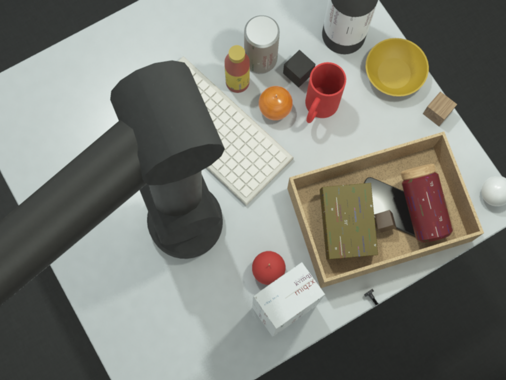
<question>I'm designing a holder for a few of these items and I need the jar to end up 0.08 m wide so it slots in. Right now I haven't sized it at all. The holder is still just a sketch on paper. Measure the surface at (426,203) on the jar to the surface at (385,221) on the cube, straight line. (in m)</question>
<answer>0.08 m</answer>
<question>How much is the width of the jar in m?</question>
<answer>0.07 m</answer>
